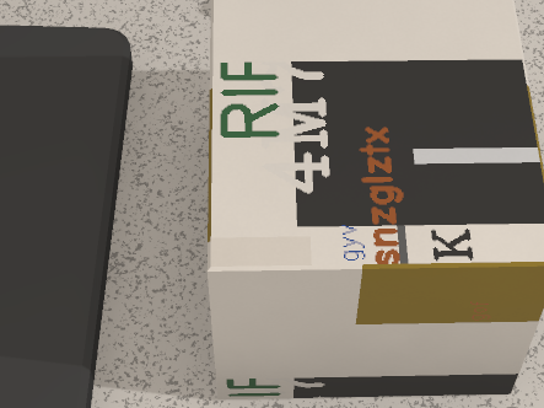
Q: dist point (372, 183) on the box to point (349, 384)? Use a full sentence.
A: The straight-line distance between point (372, 183) on the box and point (349, 384) is 6.6 cm.
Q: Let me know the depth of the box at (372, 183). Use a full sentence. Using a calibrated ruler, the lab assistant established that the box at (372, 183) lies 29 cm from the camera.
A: The z-distance from the camera to the box at (372, 183) is 29 cm.
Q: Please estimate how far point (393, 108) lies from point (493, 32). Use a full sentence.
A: The vector from point (393, 108) to point (493, 32) has a length of 3.8 cm.
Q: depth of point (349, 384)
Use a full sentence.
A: The z-distance from the camera to point (349, 384) is 32.8 cm.
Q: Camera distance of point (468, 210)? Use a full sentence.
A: The distance from the camera to point (468, 210) is 28.6 cm.
